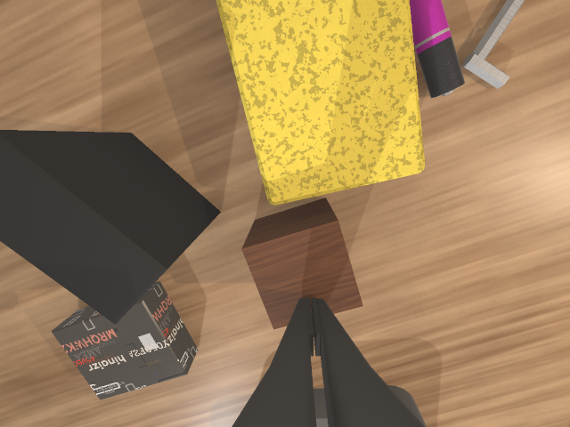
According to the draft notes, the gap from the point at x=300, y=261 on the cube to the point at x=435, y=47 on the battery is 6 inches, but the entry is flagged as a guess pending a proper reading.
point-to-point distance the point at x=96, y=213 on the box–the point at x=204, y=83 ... 3 inches
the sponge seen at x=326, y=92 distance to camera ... 4 inches
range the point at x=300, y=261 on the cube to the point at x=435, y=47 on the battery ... 4 inches
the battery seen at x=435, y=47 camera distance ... 5 inches
